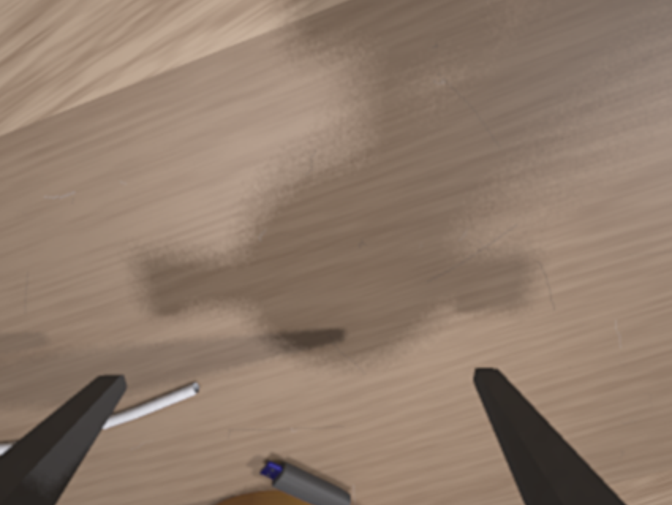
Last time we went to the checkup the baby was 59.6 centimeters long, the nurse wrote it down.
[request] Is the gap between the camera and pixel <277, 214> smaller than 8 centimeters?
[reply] No
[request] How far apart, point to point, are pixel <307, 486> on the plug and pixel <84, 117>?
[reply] ~16.1 centimeters
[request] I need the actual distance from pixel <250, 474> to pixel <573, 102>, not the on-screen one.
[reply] ~19.2 centimeters
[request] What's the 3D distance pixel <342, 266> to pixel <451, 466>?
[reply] ~11.2 centimeters
